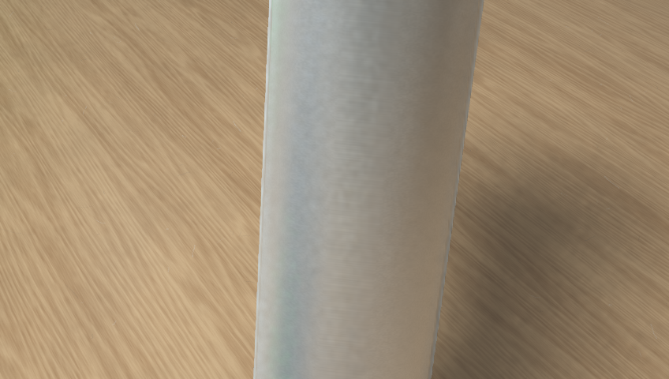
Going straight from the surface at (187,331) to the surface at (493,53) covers 0.533 m.
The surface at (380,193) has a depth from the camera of 0.282 m.
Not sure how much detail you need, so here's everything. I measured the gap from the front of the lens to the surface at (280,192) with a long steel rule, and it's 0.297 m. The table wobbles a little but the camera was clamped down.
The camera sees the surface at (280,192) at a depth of 0.297 m.
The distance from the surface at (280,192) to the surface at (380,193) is 0.036 m.
